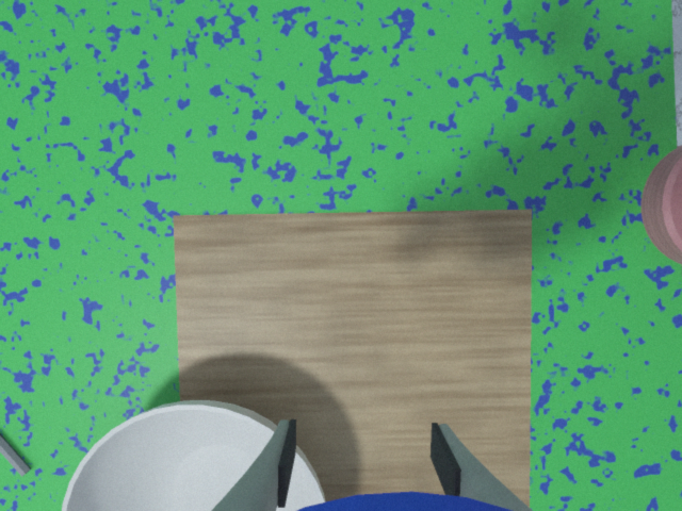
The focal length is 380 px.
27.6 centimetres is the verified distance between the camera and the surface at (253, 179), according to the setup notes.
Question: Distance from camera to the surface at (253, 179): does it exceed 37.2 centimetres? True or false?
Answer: False

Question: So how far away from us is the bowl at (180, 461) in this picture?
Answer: 28.1 centimetres

